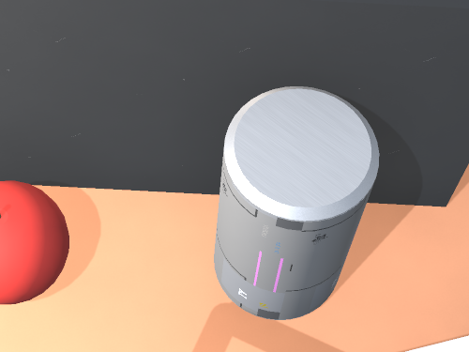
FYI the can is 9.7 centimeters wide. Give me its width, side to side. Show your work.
True span: about 9.7 cm (from the question)
No estimate is needed, so the answer is 9.7 cm.
